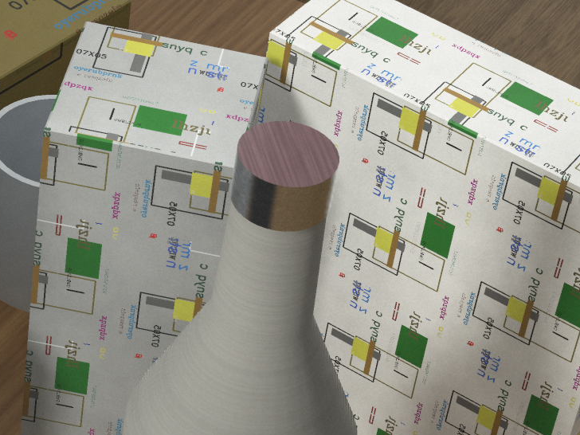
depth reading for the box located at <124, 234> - 83.9 centimeters
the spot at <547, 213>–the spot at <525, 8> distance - 203.9 centimeters
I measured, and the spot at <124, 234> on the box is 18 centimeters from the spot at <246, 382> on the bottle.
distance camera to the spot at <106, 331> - 89.9 centimeters
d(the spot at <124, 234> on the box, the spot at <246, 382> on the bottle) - 18 centimeters
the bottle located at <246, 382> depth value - 69.8 centimeters
